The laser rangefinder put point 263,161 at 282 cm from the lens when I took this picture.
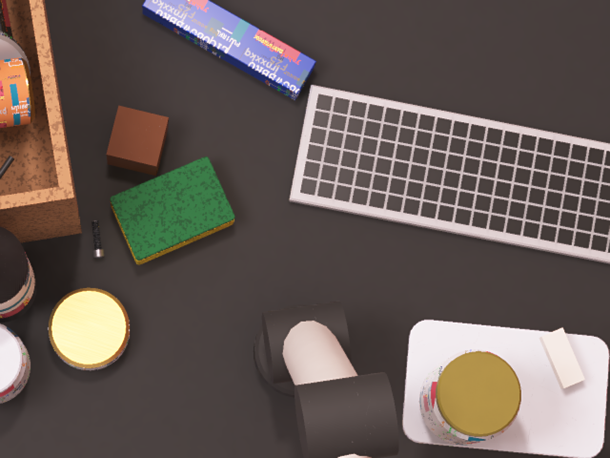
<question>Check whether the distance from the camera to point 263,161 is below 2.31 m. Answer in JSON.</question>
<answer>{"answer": false}</answer>
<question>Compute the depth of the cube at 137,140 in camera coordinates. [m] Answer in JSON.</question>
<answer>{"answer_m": 2.74}</answer>
